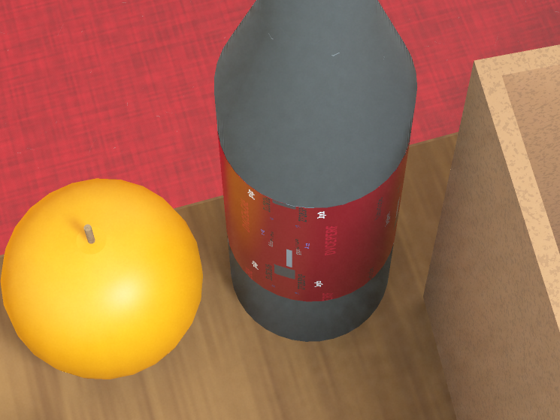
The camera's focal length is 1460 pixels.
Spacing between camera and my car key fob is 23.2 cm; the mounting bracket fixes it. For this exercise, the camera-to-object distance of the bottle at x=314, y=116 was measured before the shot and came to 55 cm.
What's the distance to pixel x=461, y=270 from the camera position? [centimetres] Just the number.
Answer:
64.1
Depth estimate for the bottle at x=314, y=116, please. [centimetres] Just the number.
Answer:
55
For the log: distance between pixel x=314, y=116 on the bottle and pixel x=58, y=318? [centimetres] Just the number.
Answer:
18.4
